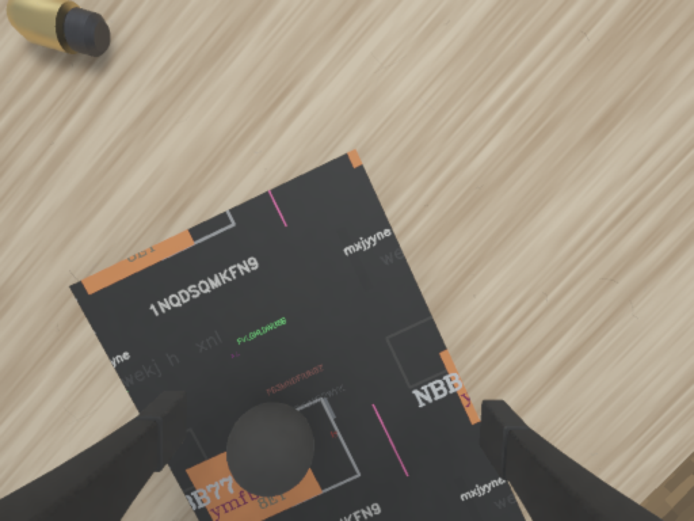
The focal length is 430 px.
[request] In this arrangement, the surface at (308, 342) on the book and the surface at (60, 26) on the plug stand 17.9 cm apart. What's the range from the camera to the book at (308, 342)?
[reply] 21.2 cm.
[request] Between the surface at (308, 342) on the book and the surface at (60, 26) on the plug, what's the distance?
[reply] 17.9 cm.
